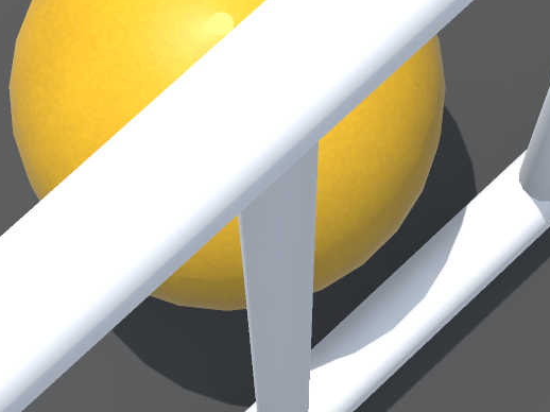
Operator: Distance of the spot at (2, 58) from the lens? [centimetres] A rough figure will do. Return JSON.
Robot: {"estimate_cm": 36}
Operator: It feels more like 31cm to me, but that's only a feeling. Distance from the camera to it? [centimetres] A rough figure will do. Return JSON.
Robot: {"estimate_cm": 36}
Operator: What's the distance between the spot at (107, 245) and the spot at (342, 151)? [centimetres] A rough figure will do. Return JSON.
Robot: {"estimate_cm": 13}
